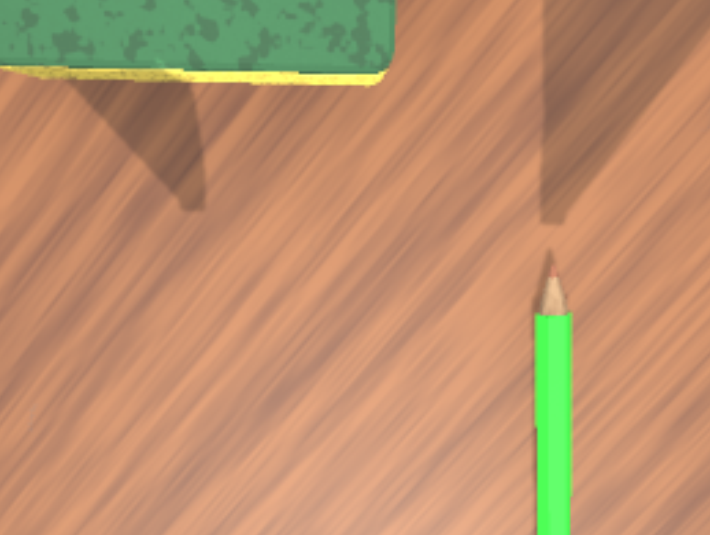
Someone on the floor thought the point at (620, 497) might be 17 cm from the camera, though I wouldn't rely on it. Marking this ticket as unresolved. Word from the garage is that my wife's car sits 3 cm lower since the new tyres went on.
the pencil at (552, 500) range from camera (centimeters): 18
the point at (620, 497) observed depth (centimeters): 19
